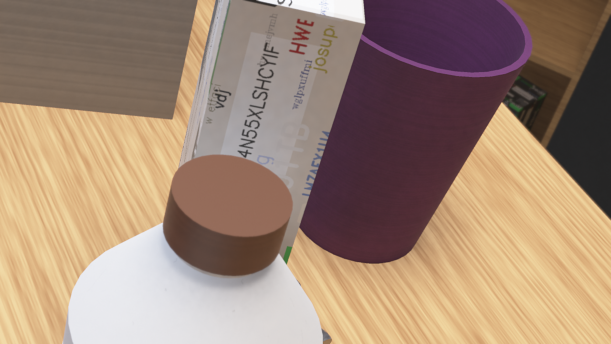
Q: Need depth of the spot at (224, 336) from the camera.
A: ~26 cm
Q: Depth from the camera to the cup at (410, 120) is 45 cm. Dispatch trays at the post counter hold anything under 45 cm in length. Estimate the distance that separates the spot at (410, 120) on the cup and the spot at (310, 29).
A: ~15 cm
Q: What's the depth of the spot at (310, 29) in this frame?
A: ~30 cm
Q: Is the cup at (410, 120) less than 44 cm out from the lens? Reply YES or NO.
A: NO
